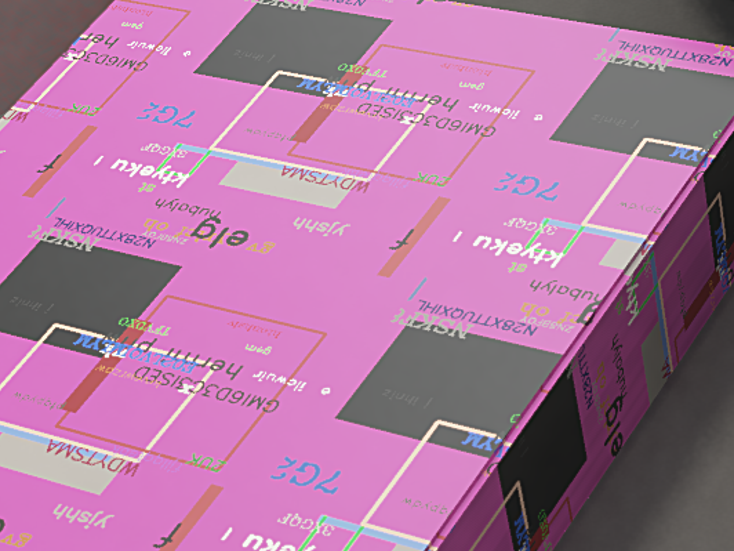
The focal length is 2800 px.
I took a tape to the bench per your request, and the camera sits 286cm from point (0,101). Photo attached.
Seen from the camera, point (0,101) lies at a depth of 286cm.
